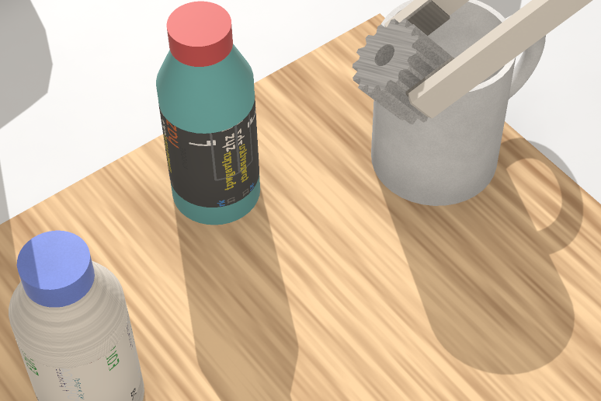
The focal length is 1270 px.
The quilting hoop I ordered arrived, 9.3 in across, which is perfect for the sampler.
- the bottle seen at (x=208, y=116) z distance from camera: 23.8 in
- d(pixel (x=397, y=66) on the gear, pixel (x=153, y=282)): 10.5 in
